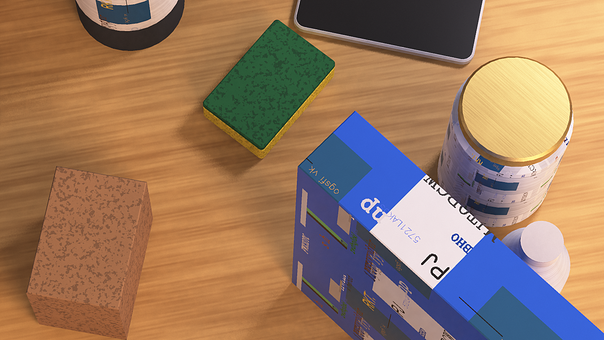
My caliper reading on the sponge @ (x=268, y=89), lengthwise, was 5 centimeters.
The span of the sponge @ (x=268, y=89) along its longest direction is 5 centimeters.
